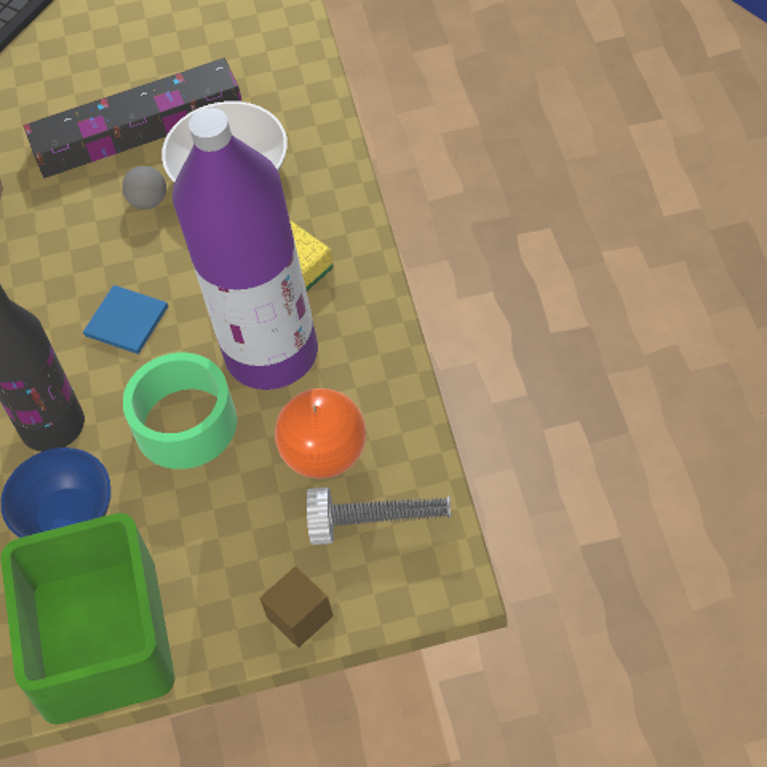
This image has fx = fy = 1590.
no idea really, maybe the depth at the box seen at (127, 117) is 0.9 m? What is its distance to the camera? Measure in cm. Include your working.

Real size ≈ 5.6 cm
Edges: (126, 92), (143, 145)
Size in pixels = √((143 − 126)² + (145 − 92)²) = 56 px
Depth = focal length × real size / size in pixels = 1590 × 5.6 / 56 = 159.0 cm
